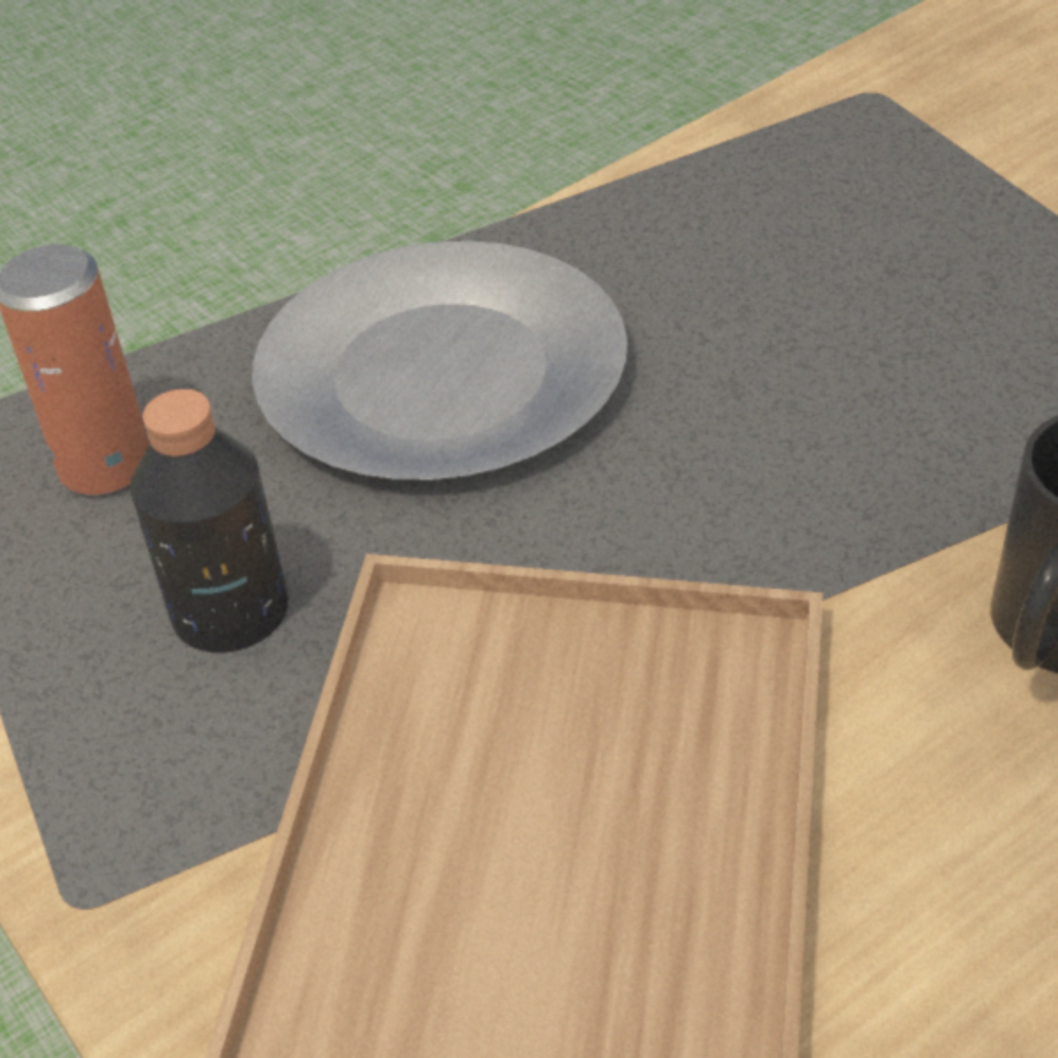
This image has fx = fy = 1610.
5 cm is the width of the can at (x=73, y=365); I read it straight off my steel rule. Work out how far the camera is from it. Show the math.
Real span ≈ 5.0 cm (your figure)
Opposite edges: (27, 386), (122, 354)
Apparent span = √((122 - 27)² + (386 - 354)²) = 100 px
Distance from the camera = focal length · real span / apparent span = 1610 · 5.0 / 100 = 80.5 cm
